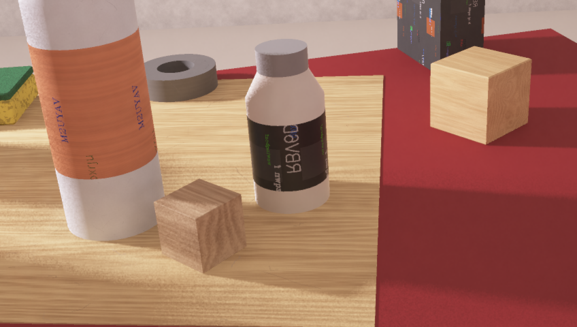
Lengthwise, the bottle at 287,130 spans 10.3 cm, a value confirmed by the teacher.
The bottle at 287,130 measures 4.5 cm across.
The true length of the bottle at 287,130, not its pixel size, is 10.3 cm.
